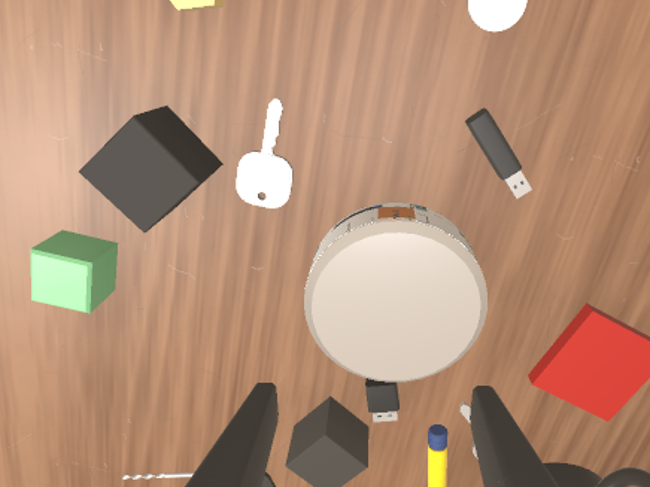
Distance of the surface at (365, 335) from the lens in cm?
approximately 23.1 centimeters

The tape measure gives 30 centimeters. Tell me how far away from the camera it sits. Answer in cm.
30 centimeters

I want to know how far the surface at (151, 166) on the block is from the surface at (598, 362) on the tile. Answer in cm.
approximately 31.3 centimeters

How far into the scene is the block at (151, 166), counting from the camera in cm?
approximately 27.3 centimeters

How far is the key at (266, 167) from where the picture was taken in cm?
approximately 31 centimeters

